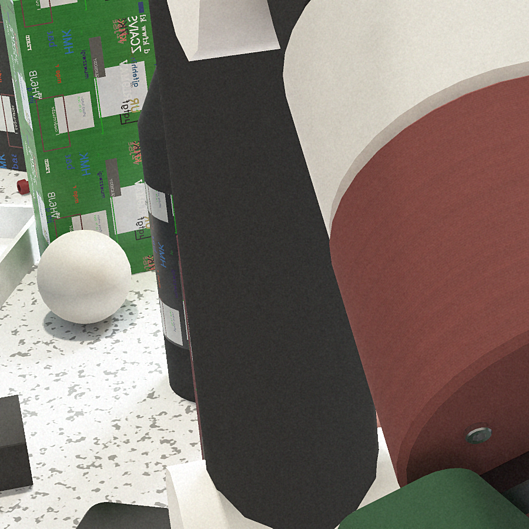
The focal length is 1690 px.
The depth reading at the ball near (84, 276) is 1173 mm.
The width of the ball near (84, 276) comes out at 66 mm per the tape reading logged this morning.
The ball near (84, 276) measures 66 mm across.
